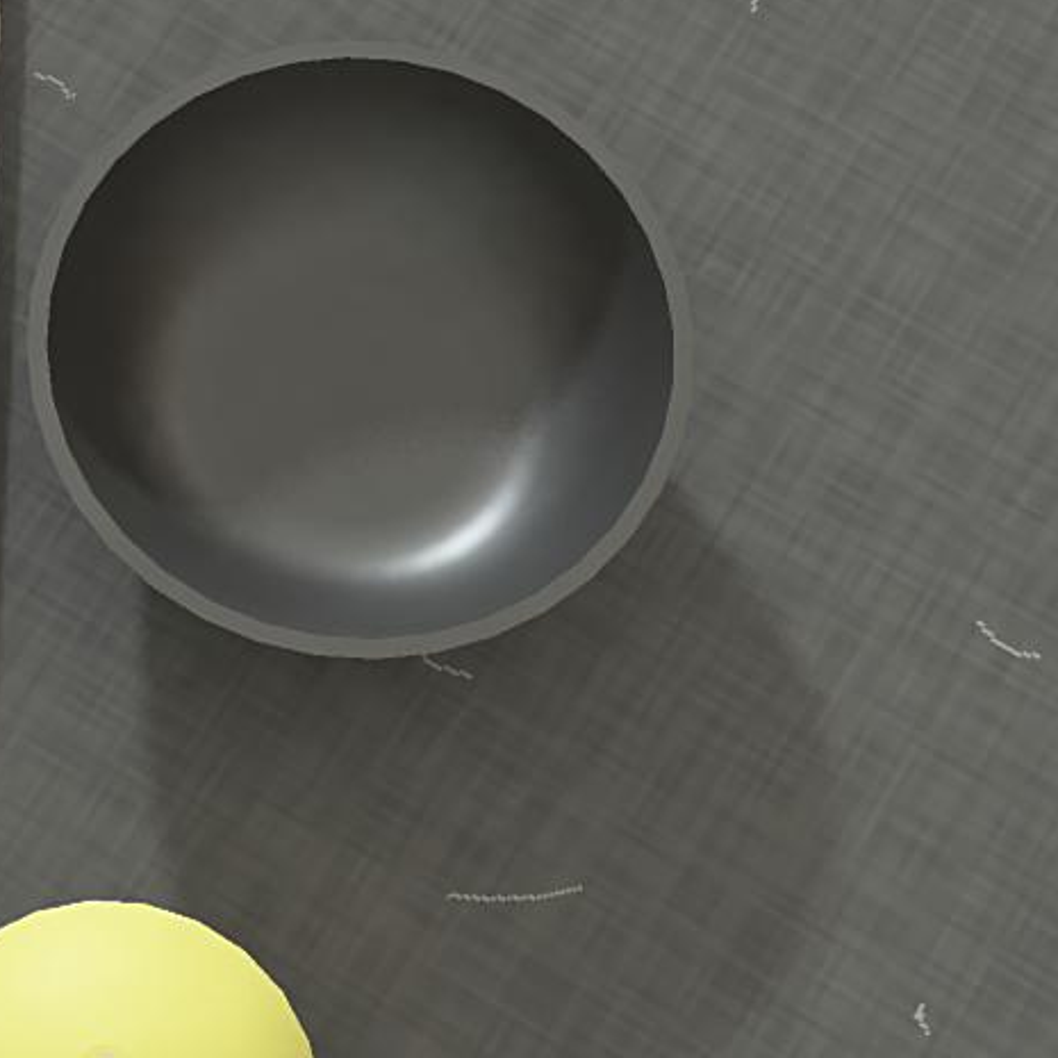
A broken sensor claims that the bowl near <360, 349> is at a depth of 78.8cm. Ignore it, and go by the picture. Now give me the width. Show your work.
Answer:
Distance from the camera ≈ 64.0 cm
Endpoints: (28, 350), (692, 350)
Size in the image = 692 - 28 = 664 px
Focal length ≈ 4200 px
Actual size = distance from the camera * size in the image / focal length = 64.0 * 664 / 4200 = 10.1 cm
